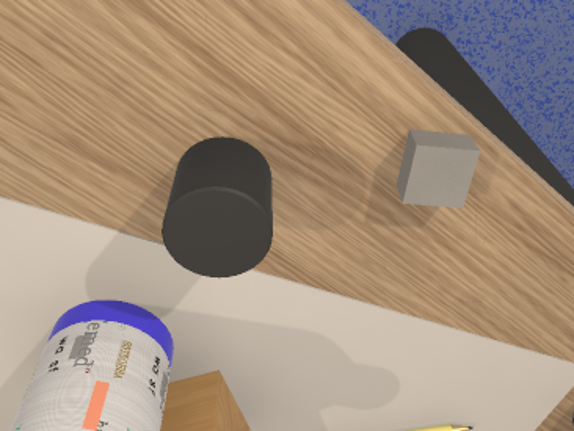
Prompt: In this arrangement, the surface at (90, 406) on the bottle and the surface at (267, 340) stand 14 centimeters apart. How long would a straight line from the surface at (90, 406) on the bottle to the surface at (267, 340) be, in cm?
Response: From the surface at (90, 406) on the bottle to the surface at (267, 340) it is 14 centimeters.

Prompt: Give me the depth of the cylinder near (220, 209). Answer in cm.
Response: The depth of the cylinder near (220, 209) is 32.3 centimeters.

